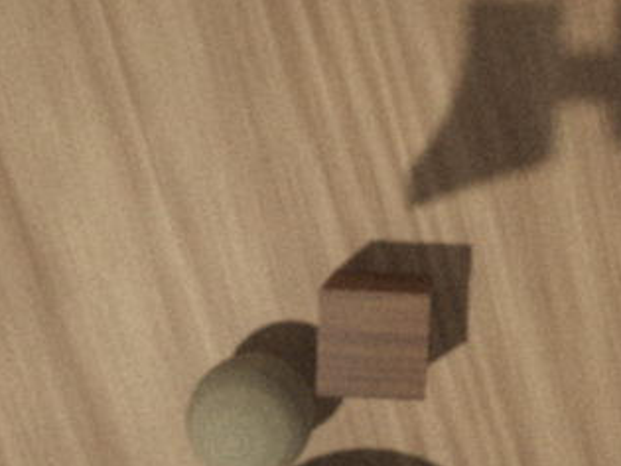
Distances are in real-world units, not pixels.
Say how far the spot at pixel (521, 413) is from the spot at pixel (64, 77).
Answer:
7.4 inches
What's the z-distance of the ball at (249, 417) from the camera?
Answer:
8.1 inches
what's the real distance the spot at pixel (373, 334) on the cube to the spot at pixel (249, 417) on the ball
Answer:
1.7 inches
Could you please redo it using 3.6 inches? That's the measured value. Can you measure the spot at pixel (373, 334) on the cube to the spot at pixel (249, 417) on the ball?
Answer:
3.6 inches
